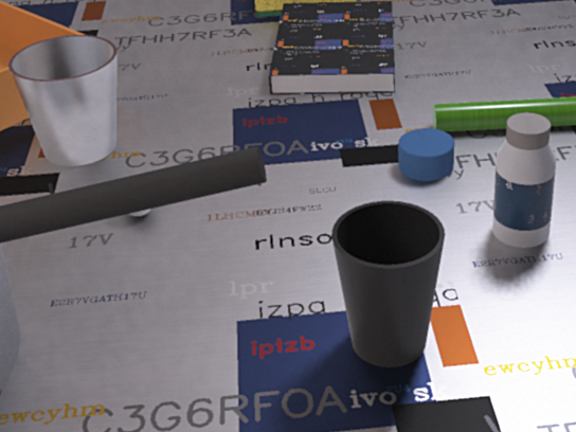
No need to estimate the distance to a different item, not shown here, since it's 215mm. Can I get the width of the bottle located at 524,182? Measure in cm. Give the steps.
Depth ≈ 68.9 cm
Edges: (496, 178), (554, 182)
Size in the image = sqrt((554 - 496)^2 + (182 - 178)^2) = 58 px
Focal length ≈ 970 px
Real size = depth * size in the image / focal length = 68.9 * 58 / 970 = 4.1 cm
